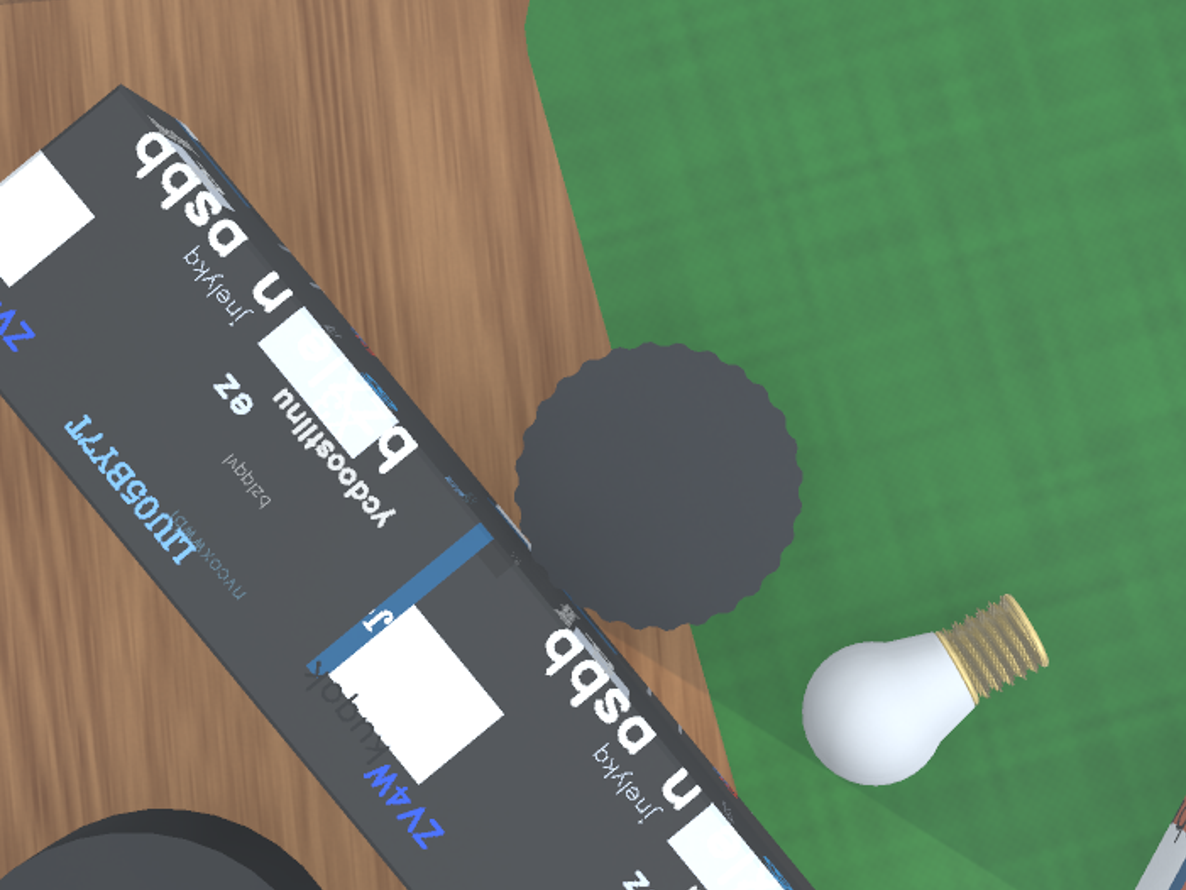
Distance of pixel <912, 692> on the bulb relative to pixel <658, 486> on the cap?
5.2 centimeters
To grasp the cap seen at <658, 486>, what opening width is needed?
4.5 centimeters
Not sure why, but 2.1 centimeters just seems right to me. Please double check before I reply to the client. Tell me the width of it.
4.5 centimeters
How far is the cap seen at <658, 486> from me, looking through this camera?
29.6 centimeters
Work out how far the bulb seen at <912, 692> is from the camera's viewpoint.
29.4 centimeters
